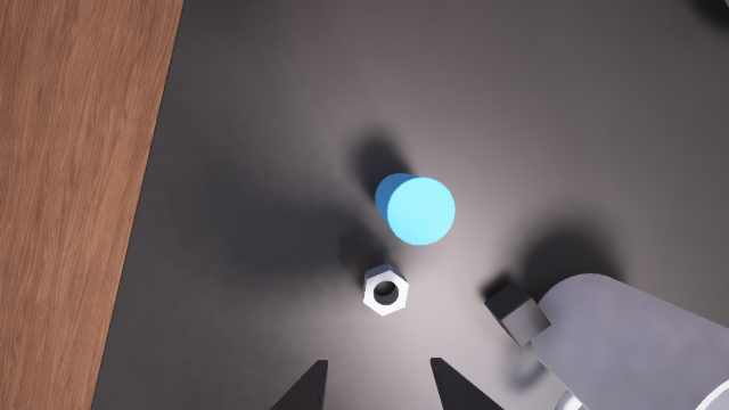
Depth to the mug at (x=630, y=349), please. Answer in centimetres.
Approximately 14 centimetres.
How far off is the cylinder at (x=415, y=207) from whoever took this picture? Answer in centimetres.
Approximately 13 centimetres.
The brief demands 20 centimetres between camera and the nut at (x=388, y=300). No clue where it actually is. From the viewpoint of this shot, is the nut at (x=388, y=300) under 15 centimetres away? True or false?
False.
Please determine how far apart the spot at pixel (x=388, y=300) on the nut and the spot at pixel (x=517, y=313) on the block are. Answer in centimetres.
Approximately 8 centimetres.
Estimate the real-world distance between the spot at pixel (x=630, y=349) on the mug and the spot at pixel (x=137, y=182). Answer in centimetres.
Approximately 109 centimetres.
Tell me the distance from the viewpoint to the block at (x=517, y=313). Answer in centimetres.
Approximately 18 centimetres.
